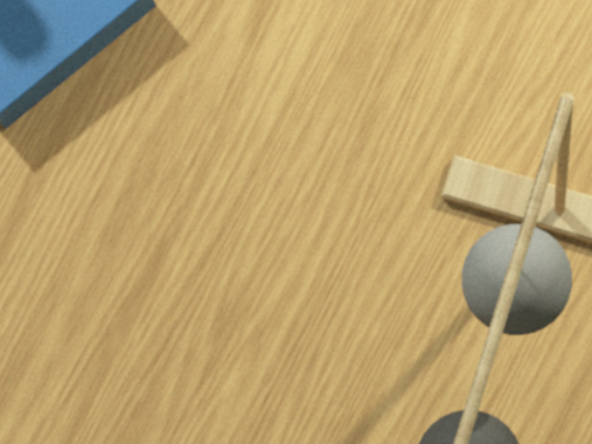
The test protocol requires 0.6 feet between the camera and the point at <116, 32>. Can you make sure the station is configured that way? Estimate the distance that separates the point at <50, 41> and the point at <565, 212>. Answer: 1.2 feet
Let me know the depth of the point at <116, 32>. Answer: 8 feet
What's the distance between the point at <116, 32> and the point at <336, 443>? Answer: 1.1 feet
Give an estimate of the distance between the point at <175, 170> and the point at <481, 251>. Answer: 1.3 feet
